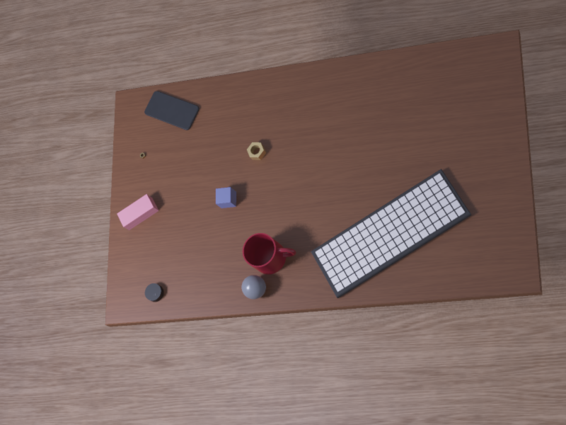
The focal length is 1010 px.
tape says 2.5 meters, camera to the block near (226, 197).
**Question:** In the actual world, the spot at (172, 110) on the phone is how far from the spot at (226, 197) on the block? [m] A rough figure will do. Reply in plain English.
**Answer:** The segment joining the spot at (172, 110) on the phone and the spot at (226, 197) on the block has a length of 0.3 meters.

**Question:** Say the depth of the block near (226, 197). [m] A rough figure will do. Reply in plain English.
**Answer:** Relative to the camera, the block near (226, 197) sits at a depth of 2.5 meters.

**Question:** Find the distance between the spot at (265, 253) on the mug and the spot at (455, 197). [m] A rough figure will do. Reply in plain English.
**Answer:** Straight-line distance, the spot at (265, 253) on the mug to the spot at (455, 197): 0.5 meters.

